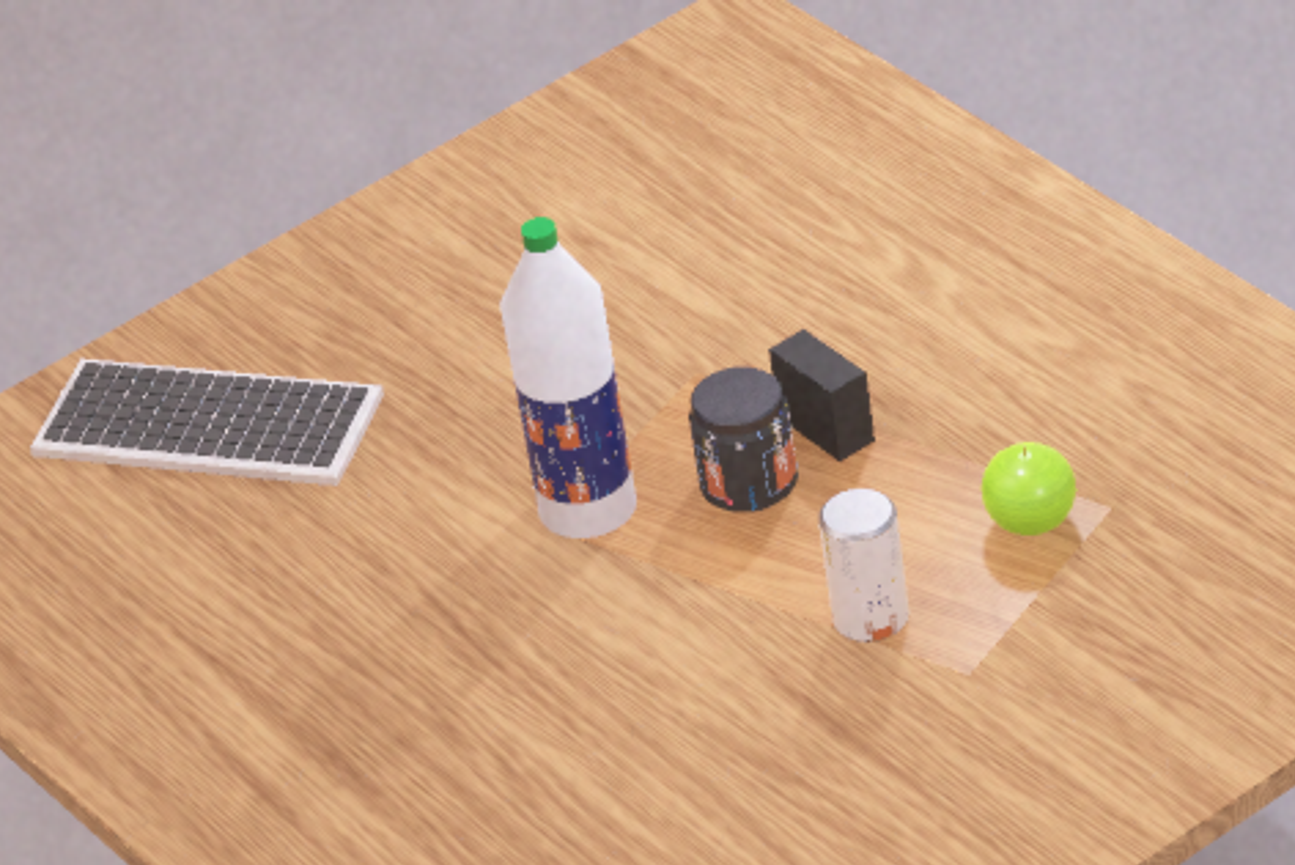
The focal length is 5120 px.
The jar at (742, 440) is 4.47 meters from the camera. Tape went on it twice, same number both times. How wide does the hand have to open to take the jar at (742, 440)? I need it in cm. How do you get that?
Depth ≈ 447.0 cm (given)
Edge pixels: (696, 446), (791, 433)
Span in the image = √((791 − 696)² + (446 − 433)²) = 96 px
Physical span = depth × span in the image ÷ focal length = 447.0 × 96 ÷ 5120 = 8.4 cm
